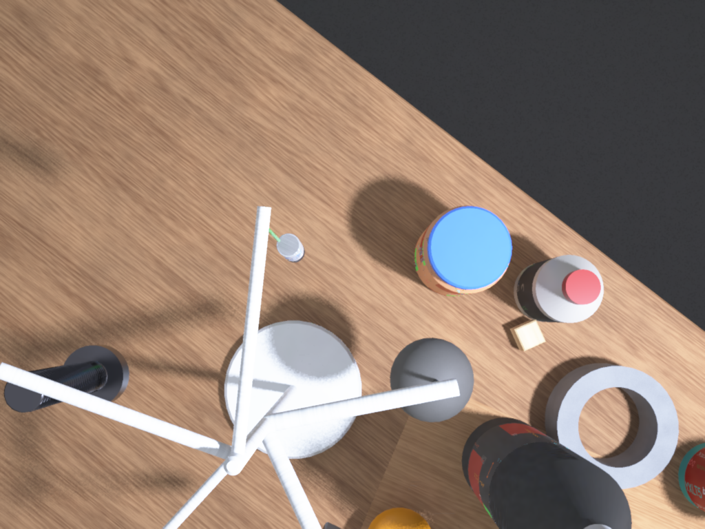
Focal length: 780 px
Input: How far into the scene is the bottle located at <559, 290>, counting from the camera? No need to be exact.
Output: ~27in
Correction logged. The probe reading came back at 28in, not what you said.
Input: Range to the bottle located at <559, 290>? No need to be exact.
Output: 28in
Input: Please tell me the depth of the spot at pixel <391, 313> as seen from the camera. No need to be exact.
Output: ~33in
